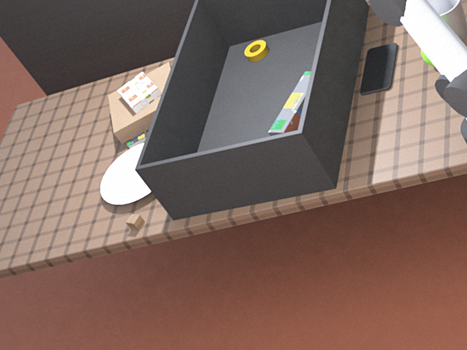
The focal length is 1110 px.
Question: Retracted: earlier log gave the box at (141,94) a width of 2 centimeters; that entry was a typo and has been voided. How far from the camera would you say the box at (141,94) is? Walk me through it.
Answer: Physical size: about 8.1 cm
Edges: (126, 102), (152, 82)
Apparent size = sqrt((152 - 126)^2 + (102 - 82)^2) = 33 px
Depth = focal length * physical size / apparent size = 1110 * 8.1 / 33 = 272.5 cm
